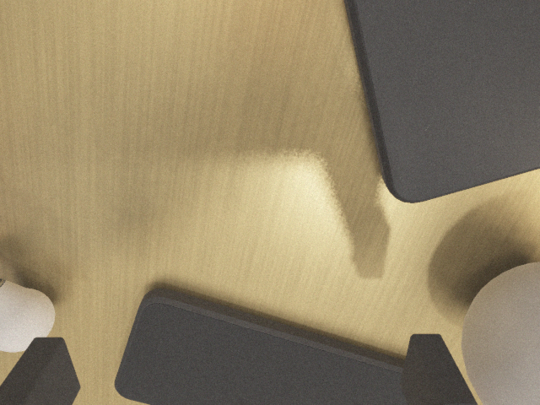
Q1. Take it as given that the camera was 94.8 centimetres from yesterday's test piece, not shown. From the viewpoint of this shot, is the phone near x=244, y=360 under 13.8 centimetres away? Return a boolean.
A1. False

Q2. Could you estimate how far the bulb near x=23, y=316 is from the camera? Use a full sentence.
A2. The distance from the camera to the bulb near x=23, y=316 is 14.2 centimetres.

